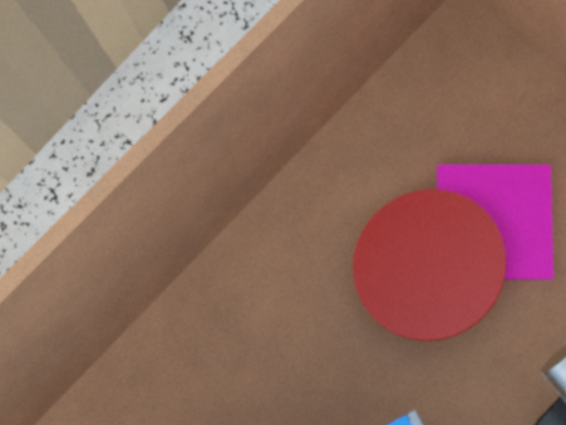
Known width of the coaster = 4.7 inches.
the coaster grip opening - 4.7 inches
